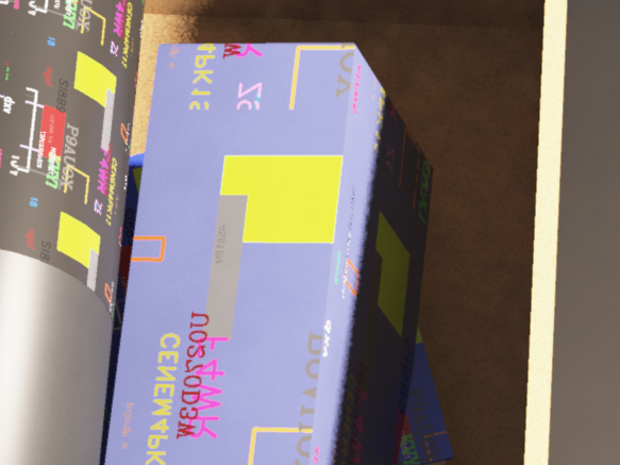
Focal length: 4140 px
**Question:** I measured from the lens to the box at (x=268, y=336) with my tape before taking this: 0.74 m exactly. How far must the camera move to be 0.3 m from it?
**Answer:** 0.44 m

